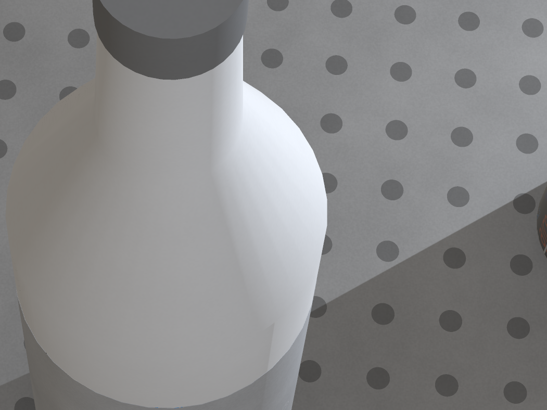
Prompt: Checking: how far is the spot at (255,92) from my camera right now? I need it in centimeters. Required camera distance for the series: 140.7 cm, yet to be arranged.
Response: 49 centimetres.

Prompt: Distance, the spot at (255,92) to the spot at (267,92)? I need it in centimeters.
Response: 23.9 centimetres.

